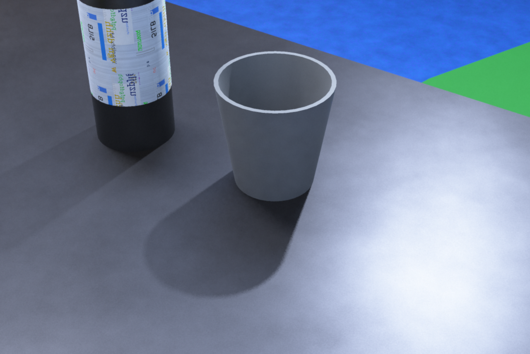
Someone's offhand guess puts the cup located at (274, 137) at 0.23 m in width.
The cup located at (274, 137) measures 0.071 m across.
